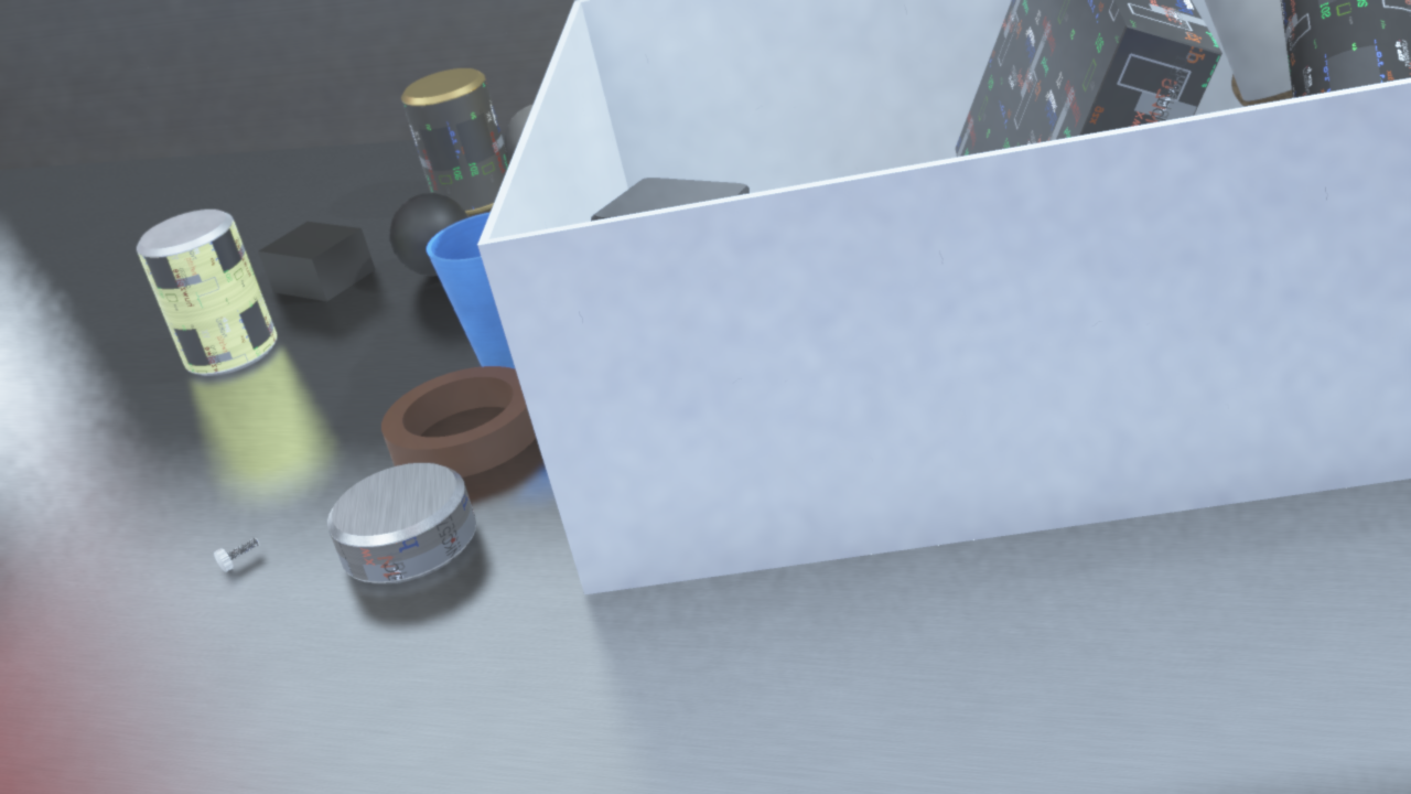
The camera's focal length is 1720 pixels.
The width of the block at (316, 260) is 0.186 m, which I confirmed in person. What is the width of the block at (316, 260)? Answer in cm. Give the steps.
Real span ≈ 18.6 cm (given)
No estimate is needed, so the answer is 18.6 cm.
